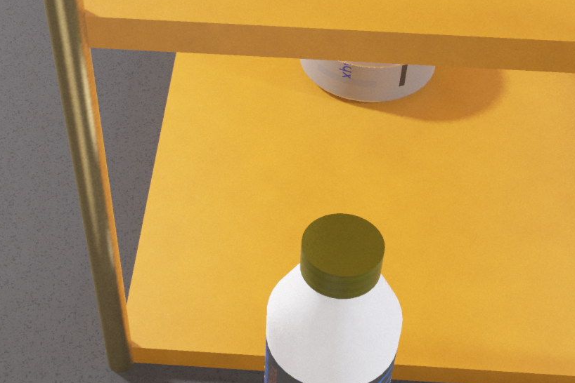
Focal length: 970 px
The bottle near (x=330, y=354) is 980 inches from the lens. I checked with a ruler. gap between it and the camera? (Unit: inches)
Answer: Roughly 14 inches. The 980 inches figure must have the wrong number or unit.
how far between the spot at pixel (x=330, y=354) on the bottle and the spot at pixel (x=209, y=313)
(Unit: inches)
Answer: 5.1 inches.
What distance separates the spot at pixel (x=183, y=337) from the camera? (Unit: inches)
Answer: 18.3 inches.
